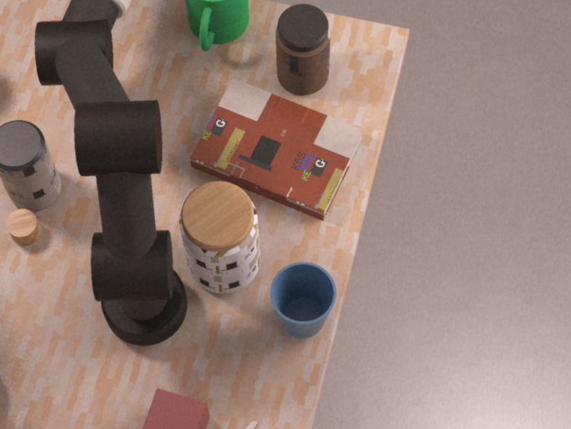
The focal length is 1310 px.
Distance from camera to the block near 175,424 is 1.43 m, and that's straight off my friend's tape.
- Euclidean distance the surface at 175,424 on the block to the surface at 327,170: 0.37 m.
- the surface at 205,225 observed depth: 1.44 m.
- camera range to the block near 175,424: 1.43 m.
